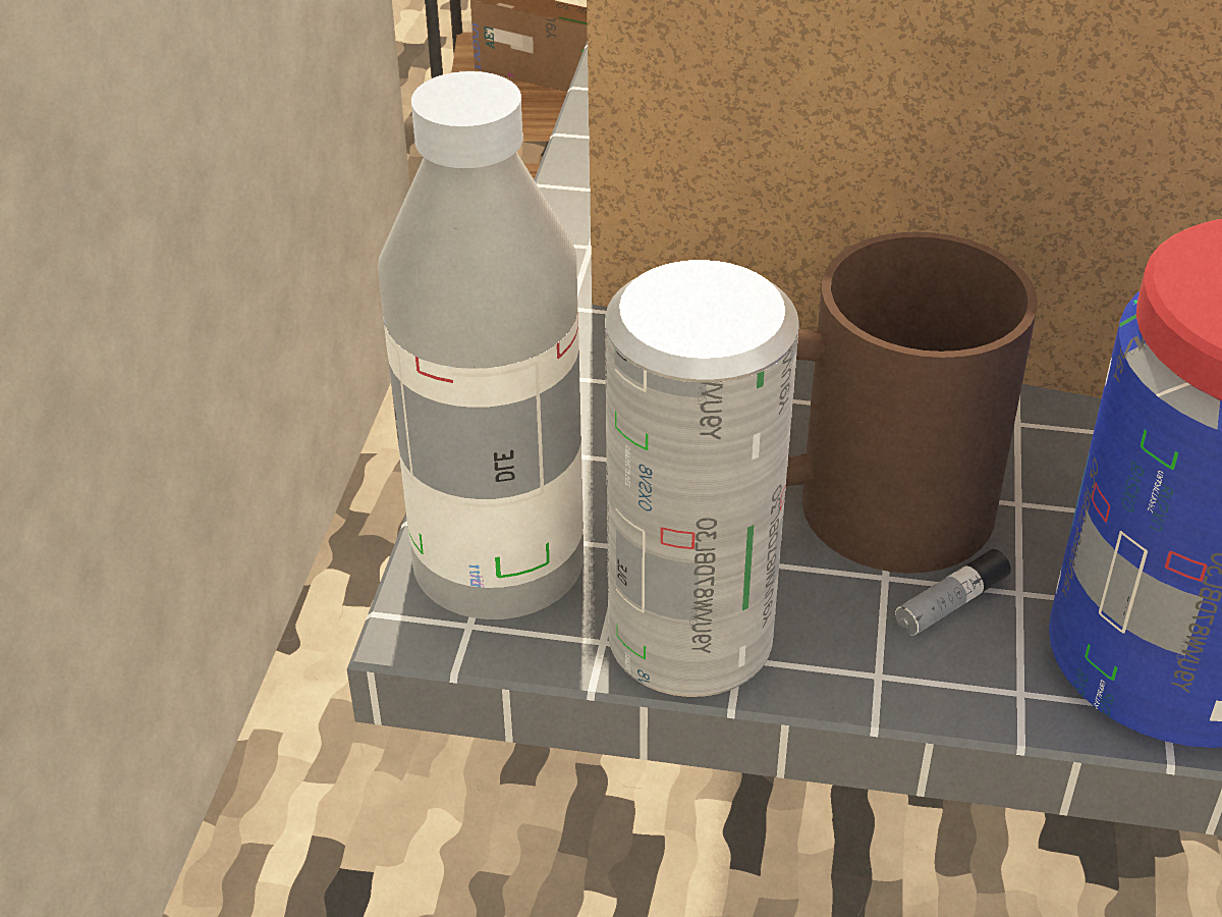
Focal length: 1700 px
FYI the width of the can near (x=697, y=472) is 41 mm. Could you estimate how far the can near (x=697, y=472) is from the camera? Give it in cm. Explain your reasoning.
True span ≈ 4.1 cm (given)
Endpoints: (607, 478), (785, 478)
Apparent span = 785 - 607 = 178 px
Depth = focal length × true span / apparent span = 1700 × 4.1 / 178 = 39.2 cm
